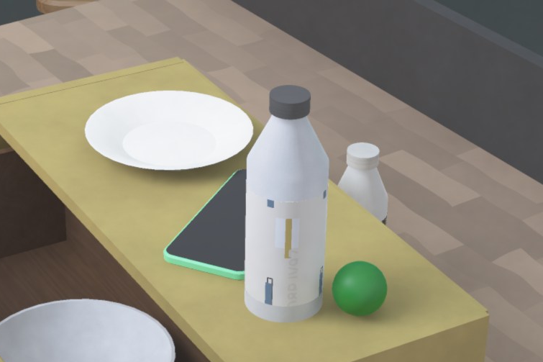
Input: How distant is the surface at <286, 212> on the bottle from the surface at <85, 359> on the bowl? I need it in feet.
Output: 1.1
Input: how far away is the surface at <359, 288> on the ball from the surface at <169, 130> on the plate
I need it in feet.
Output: 1.1
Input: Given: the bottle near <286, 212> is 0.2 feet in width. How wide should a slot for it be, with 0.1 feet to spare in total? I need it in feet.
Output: 0.3
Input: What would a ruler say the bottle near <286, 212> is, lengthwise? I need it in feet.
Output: 0.6
